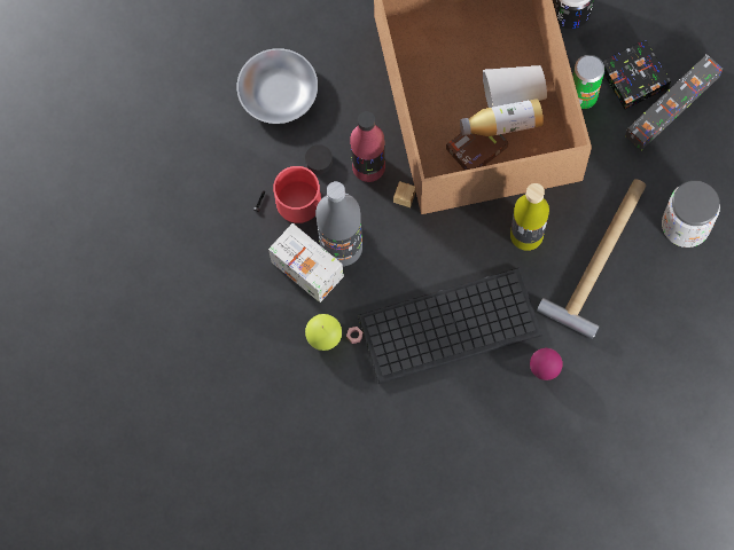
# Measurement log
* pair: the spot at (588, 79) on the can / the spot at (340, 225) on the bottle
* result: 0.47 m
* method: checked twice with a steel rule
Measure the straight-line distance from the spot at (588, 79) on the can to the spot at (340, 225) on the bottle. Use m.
0.47 m
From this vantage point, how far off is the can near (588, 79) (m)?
About 2.93 m
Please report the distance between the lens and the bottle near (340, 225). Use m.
About 2.8 m
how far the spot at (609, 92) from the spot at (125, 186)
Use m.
About 0.8 m
